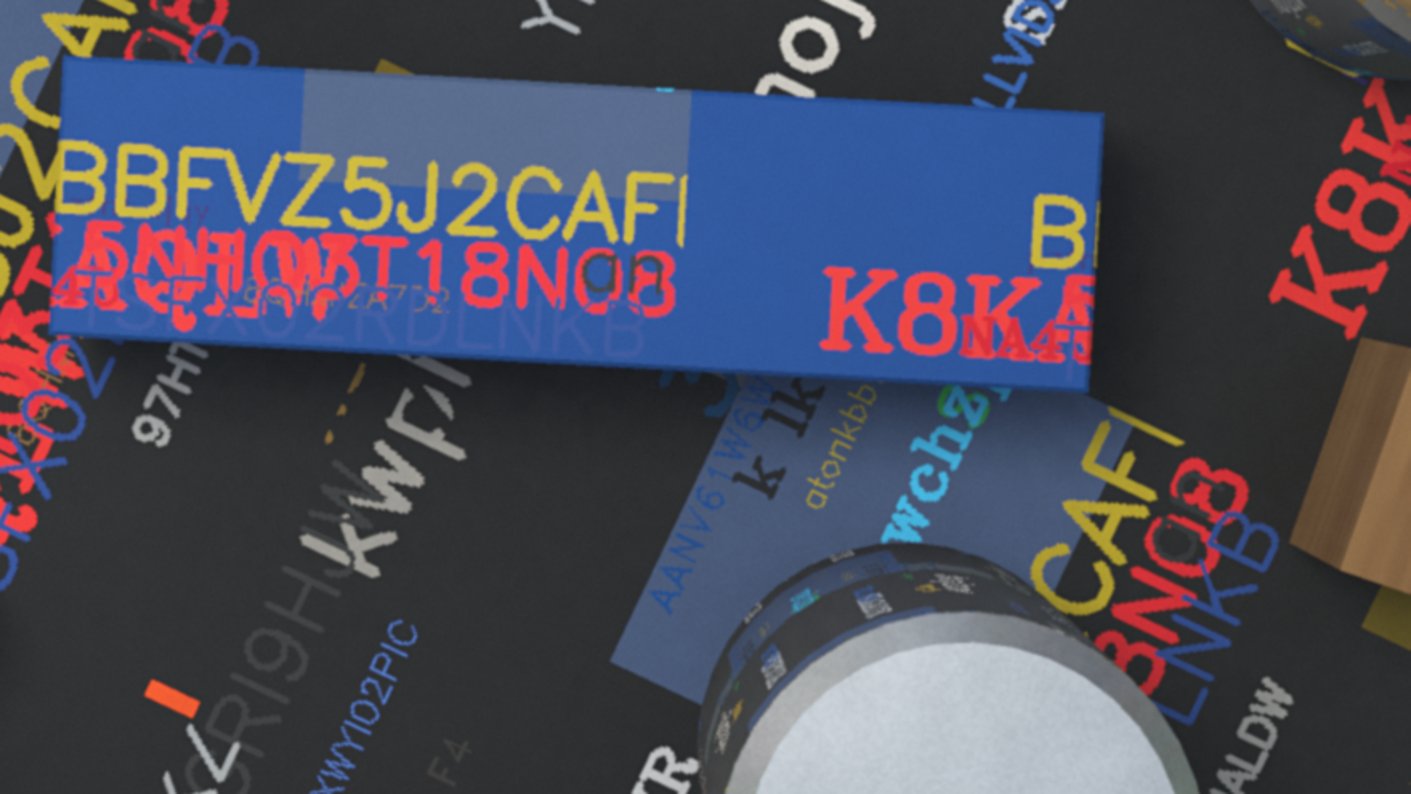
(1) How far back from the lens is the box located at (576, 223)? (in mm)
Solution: 608 millimeters
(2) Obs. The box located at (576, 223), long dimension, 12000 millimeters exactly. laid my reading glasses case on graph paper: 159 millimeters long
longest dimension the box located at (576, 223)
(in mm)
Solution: I think there's been a mix-up: it looks like 176 millimeters, not 12000 millimeters.
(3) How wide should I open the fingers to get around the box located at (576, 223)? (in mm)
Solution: 47 millimeters
